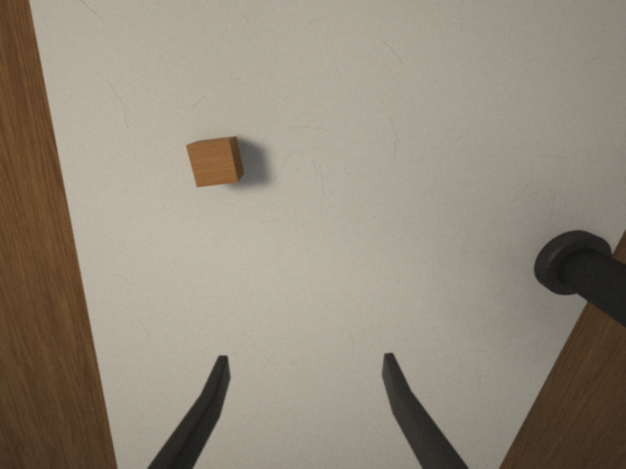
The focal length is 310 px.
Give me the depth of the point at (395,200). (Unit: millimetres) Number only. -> 381
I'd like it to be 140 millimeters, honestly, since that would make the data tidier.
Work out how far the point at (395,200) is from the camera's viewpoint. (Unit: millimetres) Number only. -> 381
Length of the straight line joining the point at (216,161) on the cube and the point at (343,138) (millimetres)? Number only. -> 141
